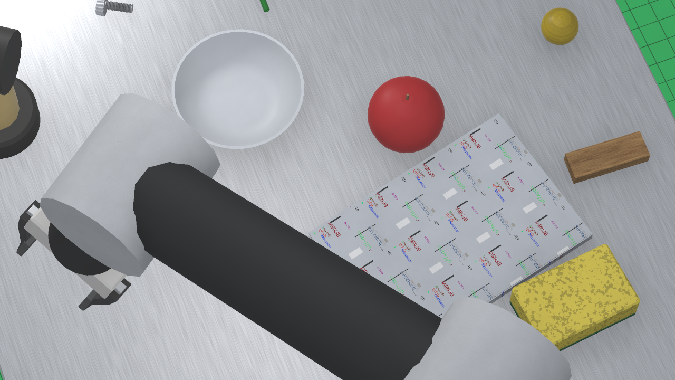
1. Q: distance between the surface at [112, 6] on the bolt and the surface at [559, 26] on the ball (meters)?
0.47
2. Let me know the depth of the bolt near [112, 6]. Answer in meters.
2.26
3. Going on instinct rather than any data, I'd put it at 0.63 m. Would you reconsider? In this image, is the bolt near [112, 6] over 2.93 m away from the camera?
no
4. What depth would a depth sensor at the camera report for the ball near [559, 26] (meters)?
2.23
